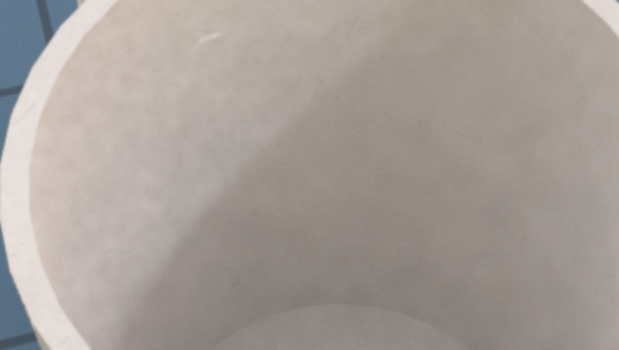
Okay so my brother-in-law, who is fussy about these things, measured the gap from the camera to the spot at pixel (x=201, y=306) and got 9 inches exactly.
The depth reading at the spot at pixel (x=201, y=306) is 9 inches.
